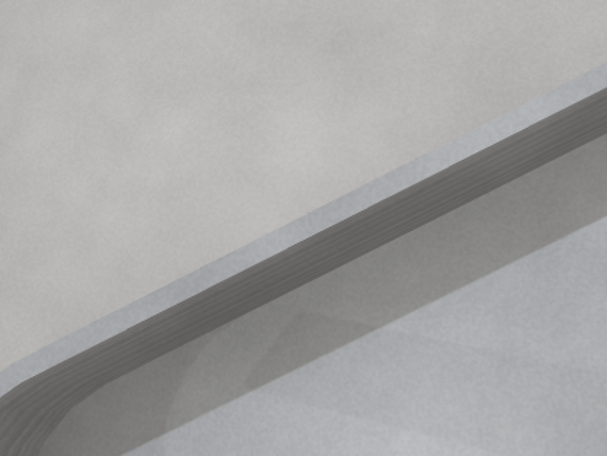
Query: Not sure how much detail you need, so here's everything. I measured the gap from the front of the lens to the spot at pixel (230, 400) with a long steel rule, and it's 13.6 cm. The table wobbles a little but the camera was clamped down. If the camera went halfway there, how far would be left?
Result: 6.8 cm
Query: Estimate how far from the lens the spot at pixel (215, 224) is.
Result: 14.9 cm
